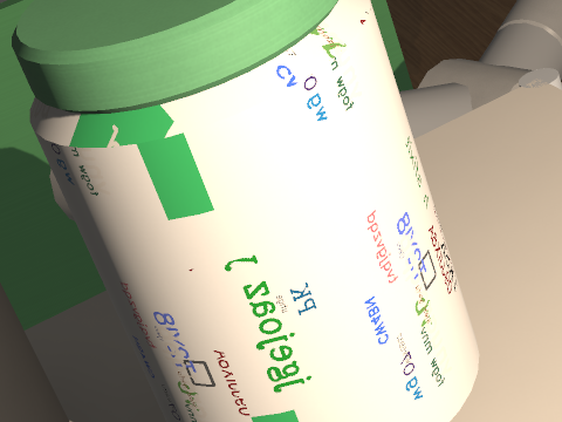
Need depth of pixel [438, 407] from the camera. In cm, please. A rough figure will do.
about 33 cm
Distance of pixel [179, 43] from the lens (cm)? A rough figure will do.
about 27 cm
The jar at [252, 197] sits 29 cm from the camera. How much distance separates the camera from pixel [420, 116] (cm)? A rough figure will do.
about 89 cm
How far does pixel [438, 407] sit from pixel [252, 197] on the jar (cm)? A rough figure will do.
about 8 cm
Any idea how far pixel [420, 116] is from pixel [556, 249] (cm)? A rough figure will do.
about 50 cm
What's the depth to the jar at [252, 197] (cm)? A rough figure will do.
29 cm
